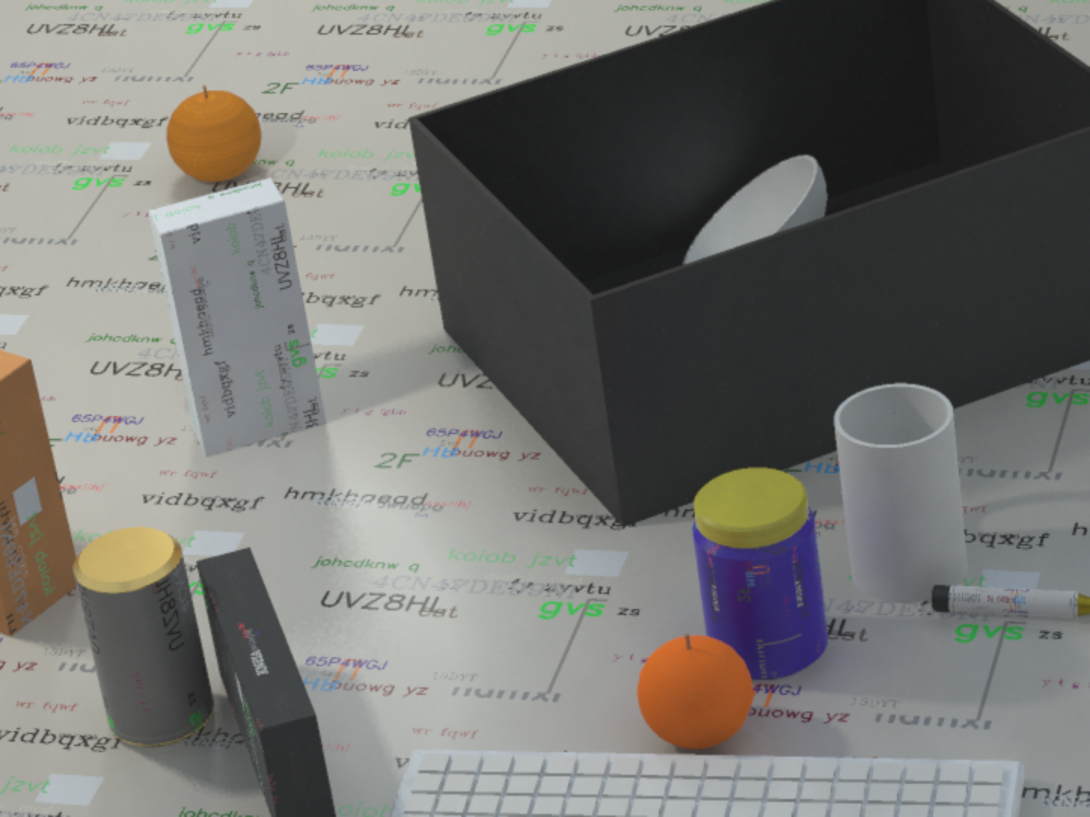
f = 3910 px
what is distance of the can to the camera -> roughly 2.33 metres
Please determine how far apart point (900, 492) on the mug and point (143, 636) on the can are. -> roughly 0.46 metres
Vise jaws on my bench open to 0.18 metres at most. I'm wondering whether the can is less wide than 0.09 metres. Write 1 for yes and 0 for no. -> 1
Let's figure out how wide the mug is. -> roughly 0.07 metres
